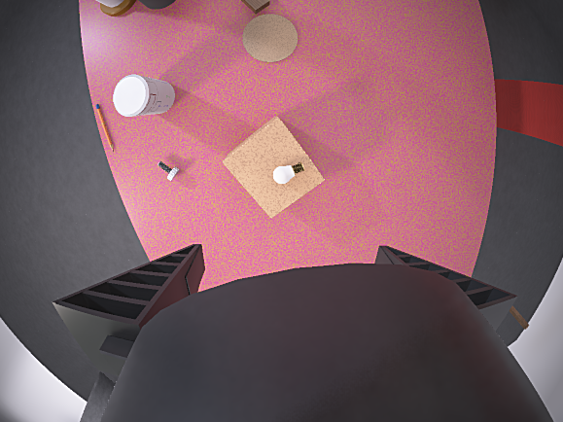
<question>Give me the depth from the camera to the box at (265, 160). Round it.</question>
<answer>0.37 m</answer>
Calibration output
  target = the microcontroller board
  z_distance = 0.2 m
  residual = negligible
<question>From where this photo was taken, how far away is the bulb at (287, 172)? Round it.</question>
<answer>0.35 m</answer>
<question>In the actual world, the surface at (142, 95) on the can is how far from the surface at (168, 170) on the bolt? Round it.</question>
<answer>0.18 m</answer>
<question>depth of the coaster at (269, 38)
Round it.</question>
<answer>0.36 m</answer>
